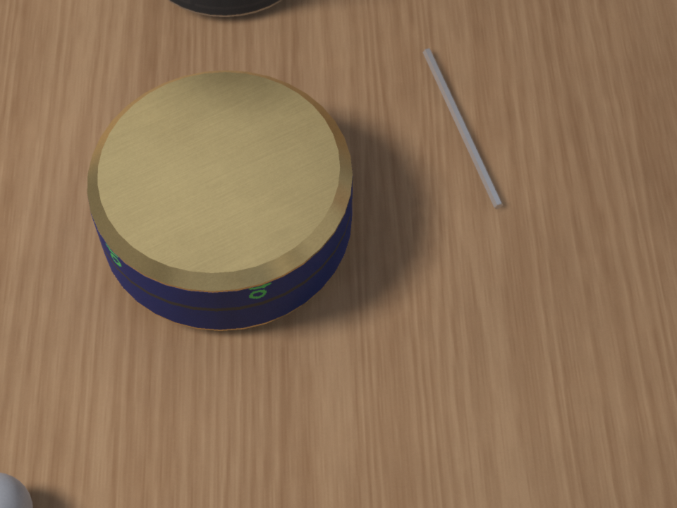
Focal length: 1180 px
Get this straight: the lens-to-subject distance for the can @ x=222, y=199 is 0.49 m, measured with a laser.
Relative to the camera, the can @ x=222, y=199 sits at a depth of 0.49 m.
